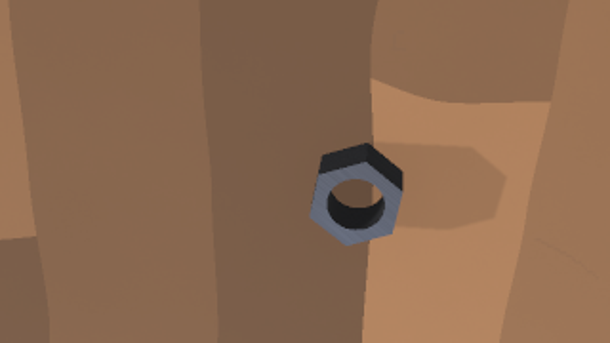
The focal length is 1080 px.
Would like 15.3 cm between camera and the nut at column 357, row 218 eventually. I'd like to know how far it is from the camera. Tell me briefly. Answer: I'd say 20.8 cm.
